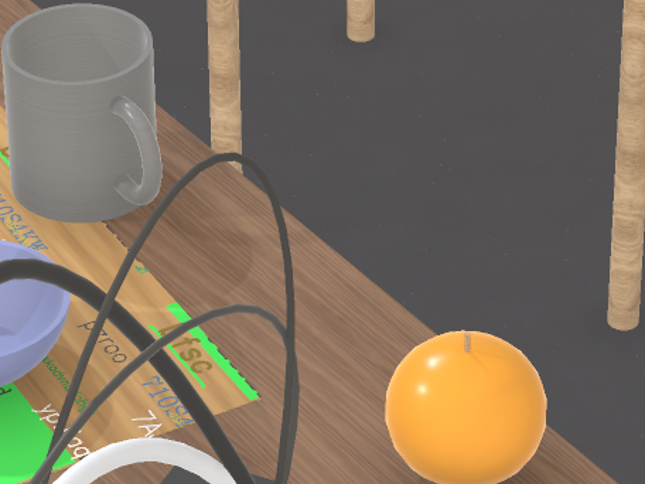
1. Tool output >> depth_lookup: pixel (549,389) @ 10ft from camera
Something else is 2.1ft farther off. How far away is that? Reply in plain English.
Going by the figure you gave, it's 12.1ft.
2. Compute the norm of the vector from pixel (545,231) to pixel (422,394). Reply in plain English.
I get 5.4ft.
